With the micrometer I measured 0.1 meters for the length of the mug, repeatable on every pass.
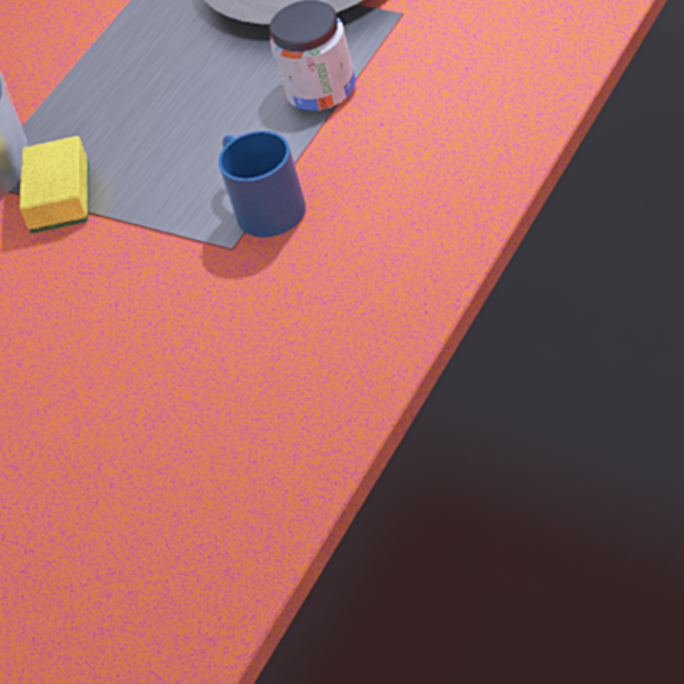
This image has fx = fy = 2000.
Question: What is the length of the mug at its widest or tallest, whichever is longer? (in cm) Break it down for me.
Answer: Physical span = 10.0 cm (your figure)
Answer: 10.0 cm
